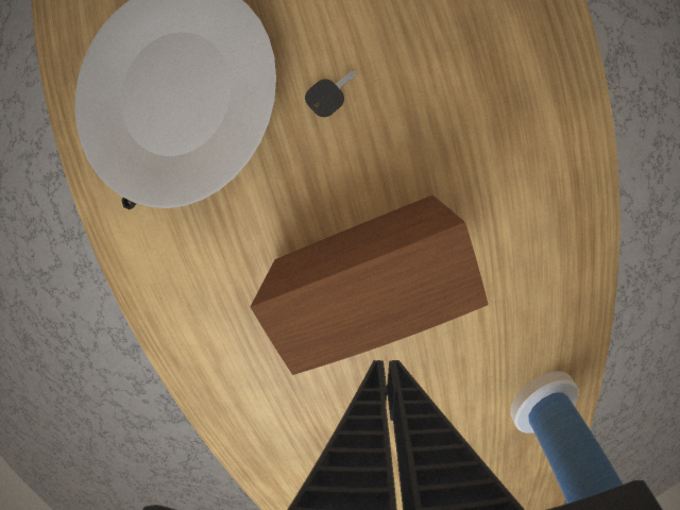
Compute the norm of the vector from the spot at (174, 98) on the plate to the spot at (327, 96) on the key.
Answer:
~12.8 centimetres
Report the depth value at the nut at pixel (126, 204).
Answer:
~28 centimetres
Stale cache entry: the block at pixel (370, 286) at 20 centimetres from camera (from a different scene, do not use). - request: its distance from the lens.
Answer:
~21.3 centimetres
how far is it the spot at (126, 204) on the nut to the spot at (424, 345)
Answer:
~31.5 centimetres
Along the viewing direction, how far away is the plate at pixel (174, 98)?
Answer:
~24.7 centimetres
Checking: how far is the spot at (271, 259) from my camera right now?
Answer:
~30 centimetres
